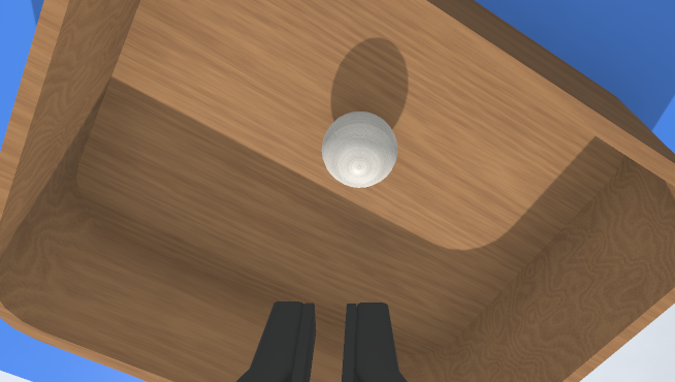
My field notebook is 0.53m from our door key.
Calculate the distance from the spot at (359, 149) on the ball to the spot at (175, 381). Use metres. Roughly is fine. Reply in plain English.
From the spot at (359, 149) on the ball to the spot at (175, 381) it is 0.14m.
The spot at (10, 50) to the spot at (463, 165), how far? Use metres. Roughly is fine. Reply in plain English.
The direct distance between the spot at (10, 50) and the spot at (463, 165) works out to 0.22m.
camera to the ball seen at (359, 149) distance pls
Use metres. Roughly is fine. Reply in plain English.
The z-distance from the camera to the ball seen at (359, 149) is 0.24m.
